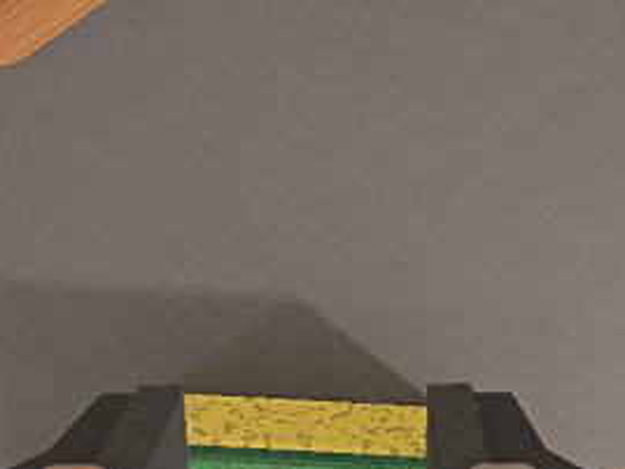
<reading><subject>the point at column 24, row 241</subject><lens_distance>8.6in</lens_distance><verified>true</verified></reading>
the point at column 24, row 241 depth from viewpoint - 8.6in
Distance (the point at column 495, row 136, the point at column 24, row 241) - 4.7in
